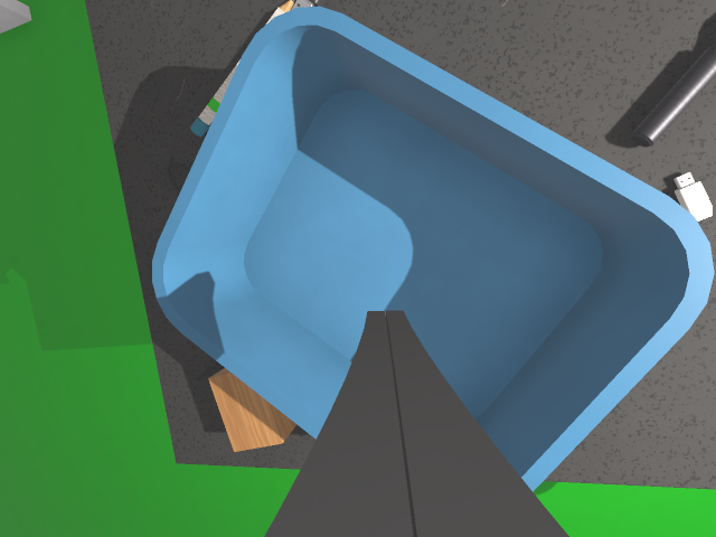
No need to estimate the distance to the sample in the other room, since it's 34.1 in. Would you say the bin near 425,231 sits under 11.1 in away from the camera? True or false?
true
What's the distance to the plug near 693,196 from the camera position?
approx. 7.8 in
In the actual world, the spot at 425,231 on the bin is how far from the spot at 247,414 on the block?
approx. 7.5 in
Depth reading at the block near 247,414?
approx. 10.6 in
